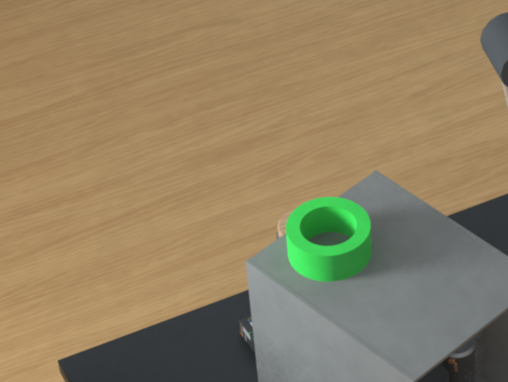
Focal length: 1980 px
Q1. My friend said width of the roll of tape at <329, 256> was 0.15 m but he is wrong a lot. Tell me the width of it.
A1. approx. 0.11 m

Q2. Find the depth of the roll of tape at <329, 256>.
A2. approx. 2.59 m

